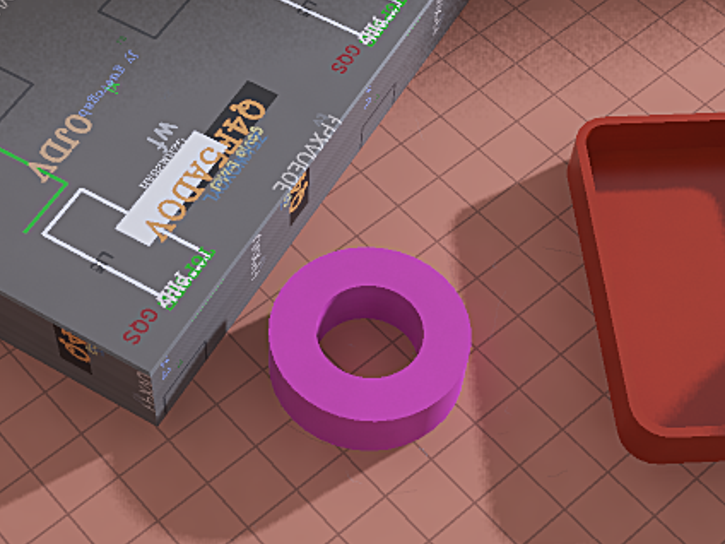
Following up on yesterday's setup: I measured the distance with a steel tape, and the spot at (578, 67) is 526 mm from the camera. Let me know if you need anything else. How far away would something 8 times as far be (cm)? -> 420.8
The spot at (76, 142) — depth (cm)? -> 45.6
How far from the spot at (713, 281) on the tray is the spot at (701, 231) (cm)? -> 1.9
